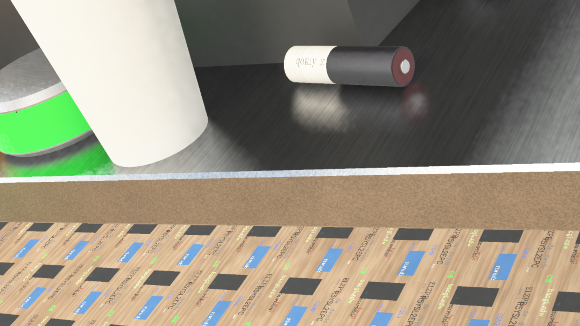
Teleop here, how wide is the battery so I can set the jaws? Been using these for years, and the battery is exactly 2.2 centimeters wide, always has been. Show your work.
True span = 2.2 cm (given)
Answer: 2.2 cm
